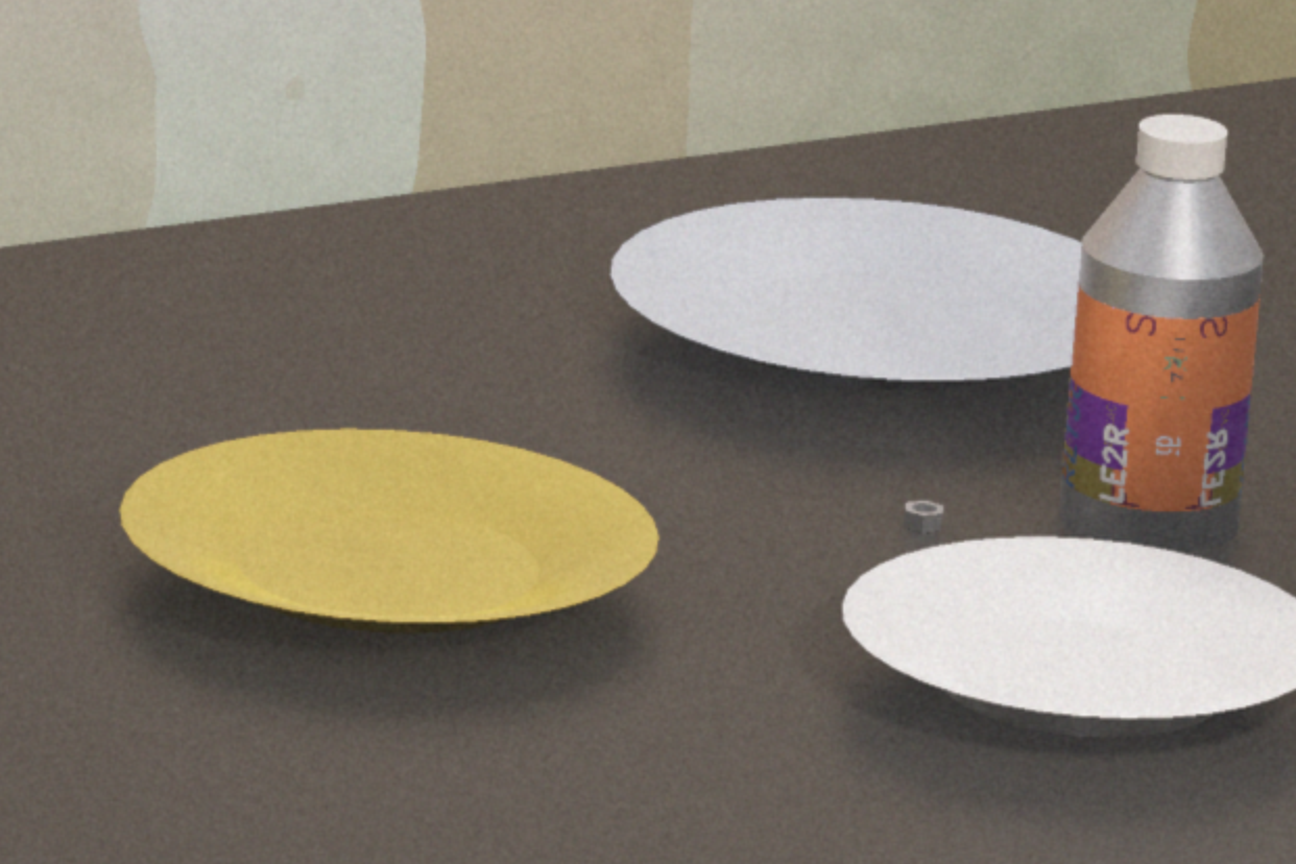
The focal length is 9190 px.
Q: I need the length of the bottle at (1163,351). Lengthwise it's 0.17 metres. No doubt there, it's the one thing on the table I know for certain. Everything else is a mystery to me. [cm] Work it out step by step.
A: True span = 17.0 cm, as given
So the length is 17.0 cm.
